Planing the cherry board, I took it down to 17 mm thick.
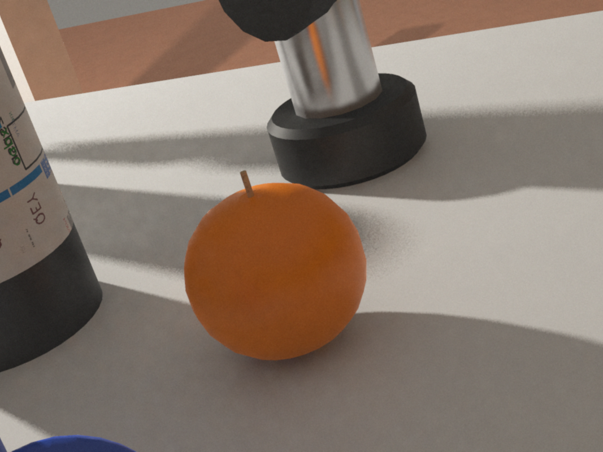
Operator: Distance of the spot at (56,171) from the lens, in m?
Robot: 0.677 m, roughly.
